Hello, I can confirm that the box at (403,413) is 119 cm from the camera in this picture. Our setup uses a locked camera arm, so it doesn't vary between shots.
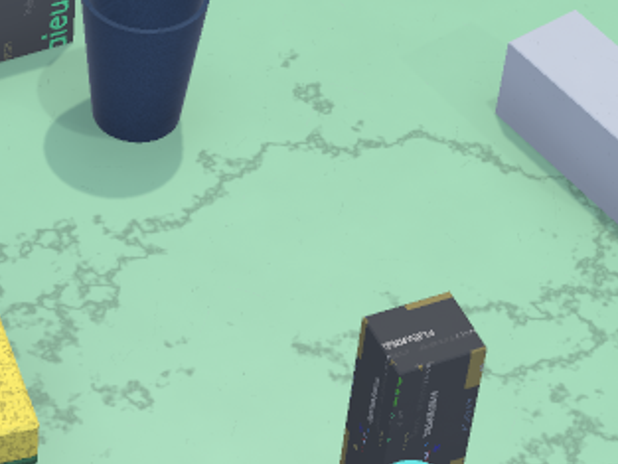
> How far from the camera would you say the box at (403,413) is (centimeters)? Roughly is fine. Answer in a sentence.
The camera is 119 cm from the box at (403,413).
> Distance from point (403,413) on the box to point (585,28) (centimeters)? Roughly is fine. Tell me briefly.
35 cm
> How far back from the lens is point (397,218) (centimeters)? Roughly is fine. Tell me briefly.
145 cm.
